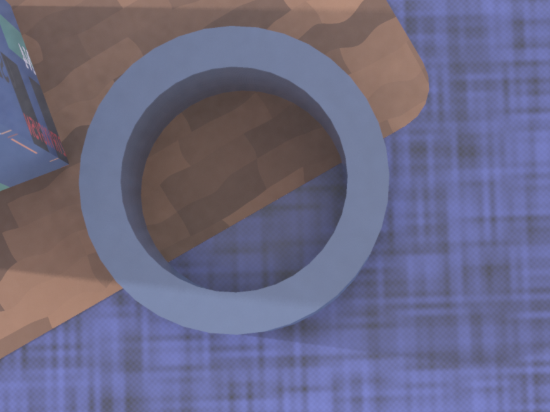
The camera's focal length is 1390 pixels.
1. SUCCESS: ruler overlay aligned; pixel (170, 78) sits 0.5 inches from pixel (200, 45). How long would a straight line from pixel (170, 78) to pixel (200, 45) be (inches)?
Straight line: 0.5 inches.
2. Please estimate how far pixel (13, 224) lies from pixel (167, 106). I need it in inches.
It comes to 2.5 inches.
